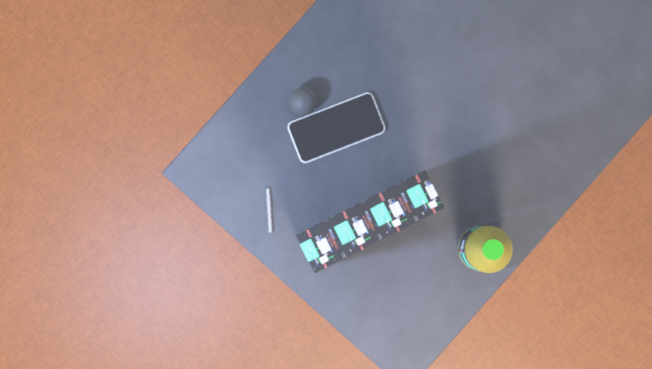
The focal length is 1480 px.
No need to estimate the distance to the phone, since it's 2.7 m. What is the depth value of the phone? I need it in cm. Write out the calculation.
Distance = 270.0 cm (from the question)
Answer: 270.0 cm
